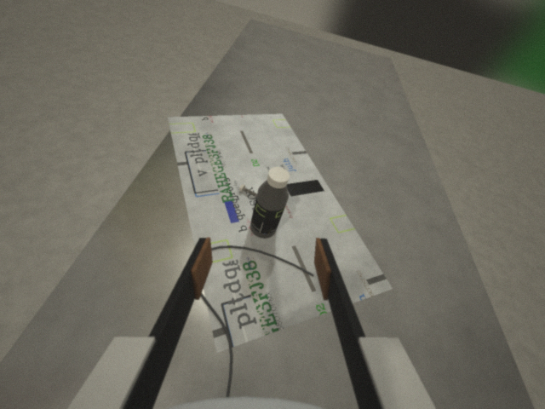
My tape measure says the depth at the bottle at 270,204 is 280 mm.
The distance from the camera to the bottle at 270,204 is 280 mm.
